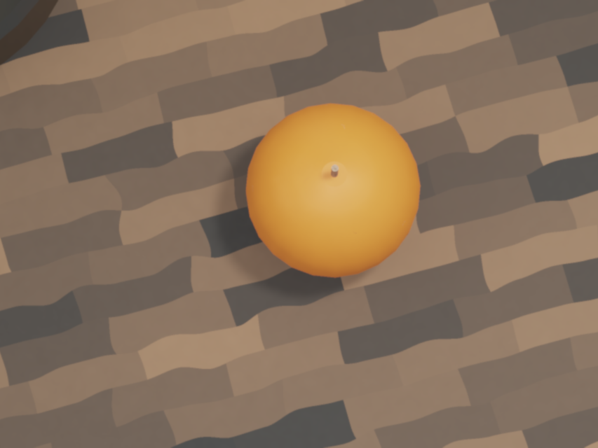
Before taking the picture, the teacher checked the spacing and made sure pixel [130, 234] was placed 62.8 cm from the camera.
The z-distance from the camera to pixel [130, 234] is 62.8 cm.
